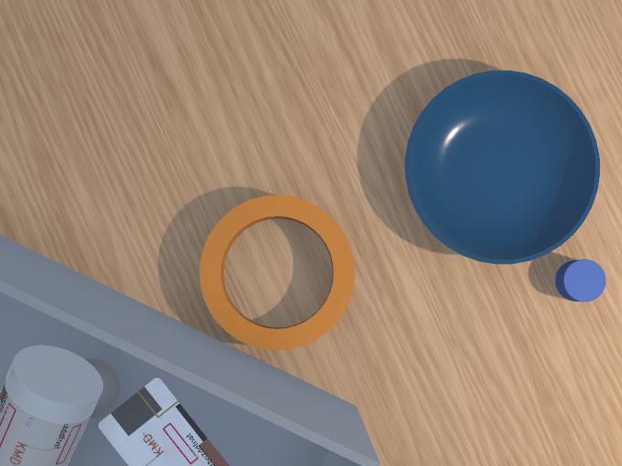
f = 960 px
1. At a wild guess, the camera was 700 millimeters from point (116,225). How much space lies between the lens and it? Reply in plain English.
It's about 670 millimeters away.
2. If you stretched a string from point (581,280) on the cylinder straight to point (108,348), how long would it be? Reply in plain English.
I'd say 326 millimeters.
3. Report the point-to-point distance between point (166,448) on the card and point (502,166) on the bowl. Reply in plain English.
304 millimeters or so.
